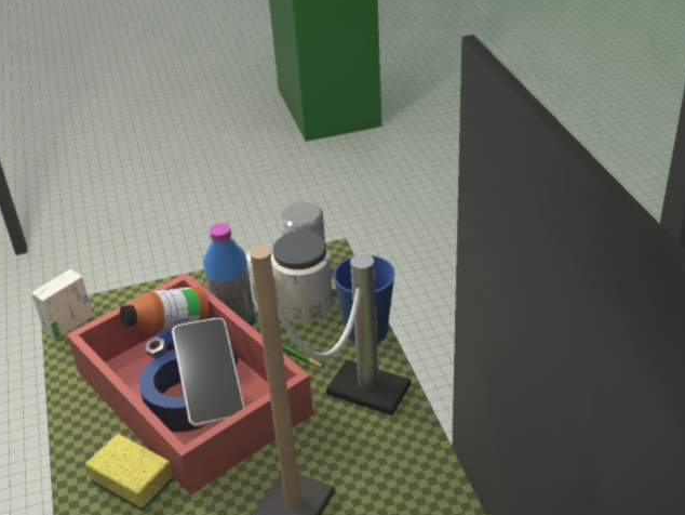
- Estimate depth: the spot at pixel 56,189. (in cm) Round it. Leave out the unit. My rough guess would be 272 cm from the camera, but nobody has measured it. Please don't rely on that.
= 306
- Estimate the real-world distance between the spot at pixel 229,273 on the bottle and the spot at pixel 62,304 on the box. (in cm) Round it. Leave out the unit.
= 27
